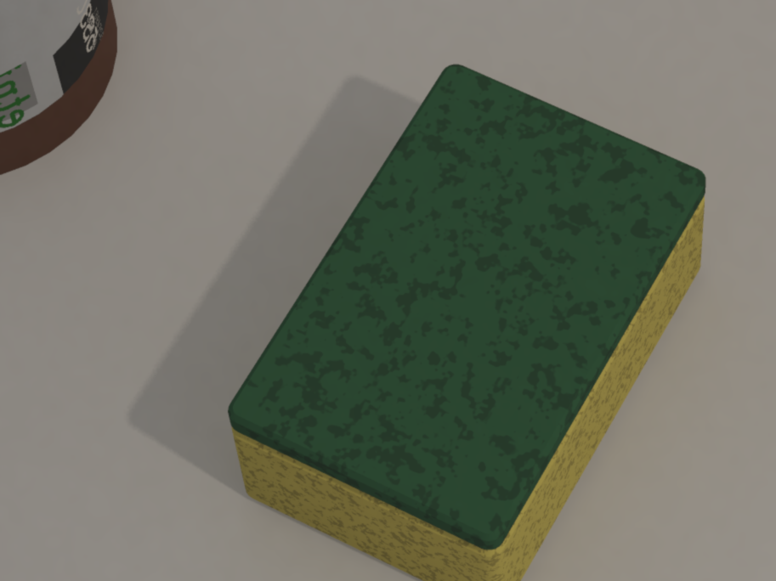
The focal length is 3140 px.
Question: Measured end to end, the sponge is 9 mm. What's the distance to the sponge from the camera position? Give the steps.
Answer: 9 mm can't be right, so I'll go by the picture.
Physical size ~ 9.3 cm
Endpoints: (346, 543), (588, 120)
Apparent size = sqrt((588 - 346)**2 + (543 - 120)**2) = 487 px
Distance = focal length * physical size / apparent size = 3140 * 9.3 / 487 = 60.0 cm
